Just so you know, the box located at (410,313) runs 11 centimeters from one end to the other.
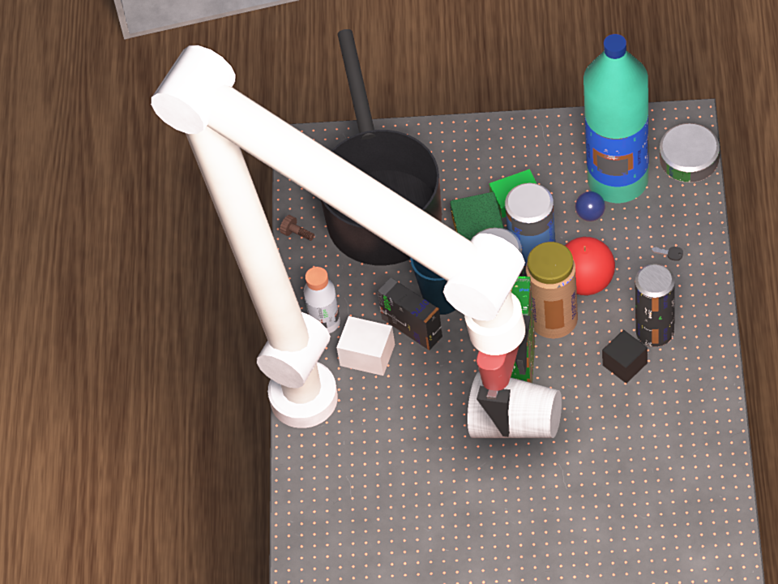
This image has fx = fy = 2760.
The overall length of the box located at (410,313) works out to 11 centimeters.
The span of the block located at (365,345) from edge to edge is 8 centimeters.
